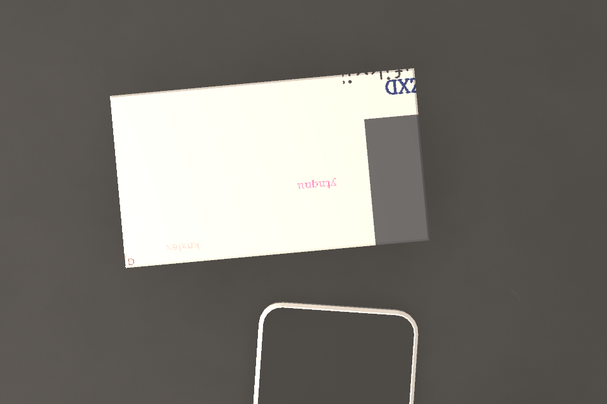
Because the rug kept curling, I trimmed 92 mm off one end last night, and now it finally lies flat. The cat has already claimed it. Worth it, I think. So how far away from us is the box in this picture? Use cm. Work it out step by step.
Actual size ≈ 11.9 cm
Edge pixels: (118, 181), (421, 154)
Size in the image = √((421 − 118)² + (181 − 154)²) = 304 px
Focal length ≈ 1140 px
Distance from the camera = focal length × actual size ÷ size in the image = 1140 × 11.9 ÷ 304 = 44.6 cm
